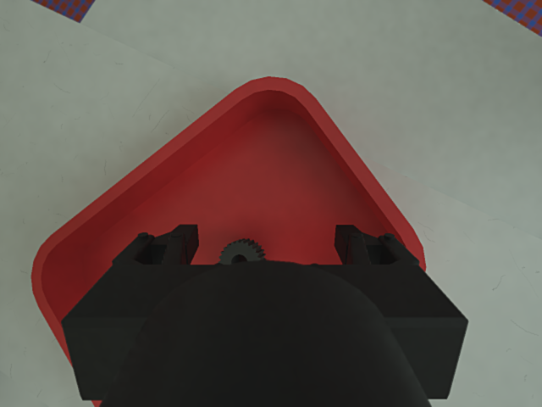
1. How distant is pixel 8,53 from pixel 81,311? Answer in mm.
Somewhere around 284 millimeters.
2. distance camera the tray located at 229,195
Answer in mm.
The depth is 218 millimeters.
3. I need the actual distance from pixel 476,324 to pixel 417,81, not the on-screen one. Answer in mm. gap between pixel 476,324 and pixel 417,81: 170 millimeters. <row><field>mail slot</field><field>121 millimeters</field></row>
I get 170 millimeters.
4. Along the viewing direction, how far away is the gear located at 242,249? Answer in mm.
211 millimeters.
